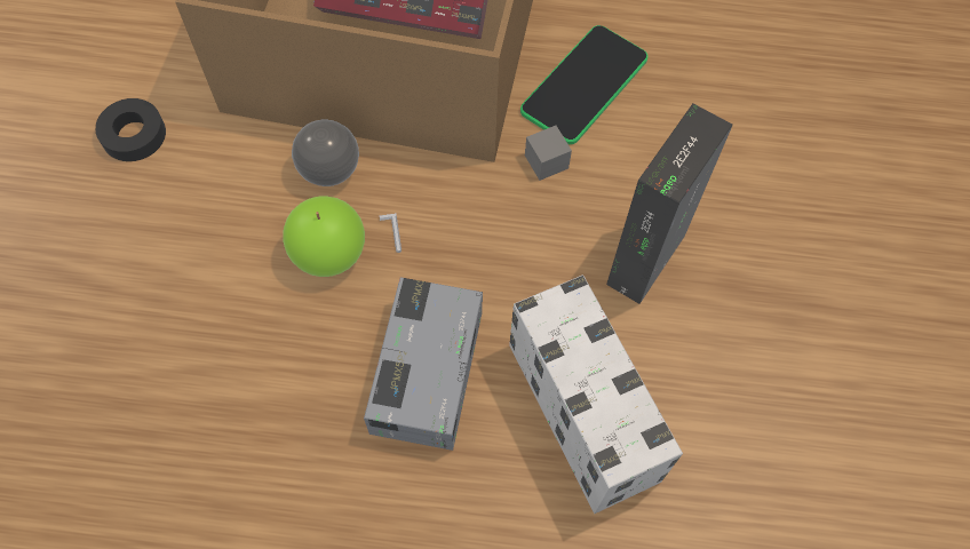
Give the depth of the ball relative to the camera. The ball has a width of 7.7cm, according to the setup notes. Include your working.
True span ~ 7.7 cm, as given
Edges: (295, 138), (354, 167)
Apparent span = sqrt((354 - 295)**2 + (167 - 138)**2) = 66 px
Focal length ~ 950 px
Distance from the camera = focal length * true span / apparent span = 950 * 7.7 / 66 = 110.8 cm
